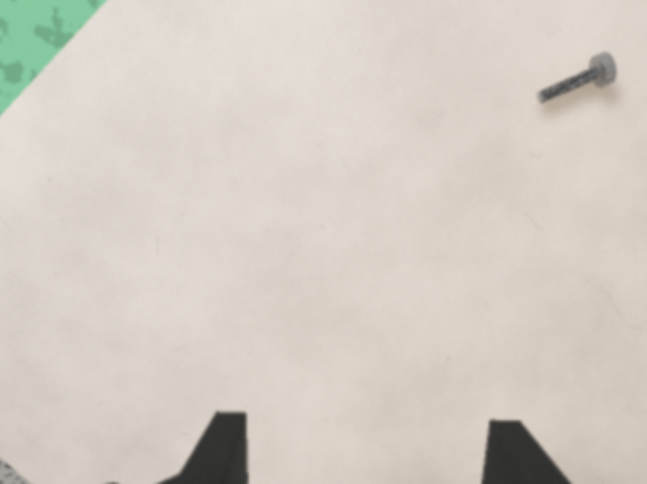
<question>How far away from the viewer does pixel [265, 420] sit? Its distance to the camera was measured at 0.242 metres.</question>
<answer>0.242 metres</answer>
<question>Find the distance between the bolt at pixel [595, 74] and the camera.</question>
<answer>Approximately 0.204 metres</answer>
